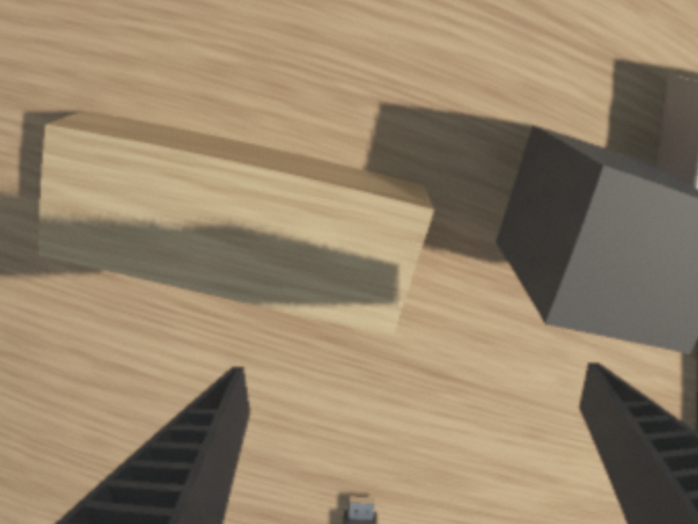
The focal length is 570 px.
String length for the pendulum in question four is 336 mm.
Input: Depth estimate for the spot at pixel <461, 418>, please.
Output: ~240 mm
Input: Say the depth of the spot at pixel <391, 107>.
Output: ~191 mm
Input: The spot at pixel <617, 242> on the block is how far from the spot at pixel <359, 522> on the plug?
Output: ~187 mm
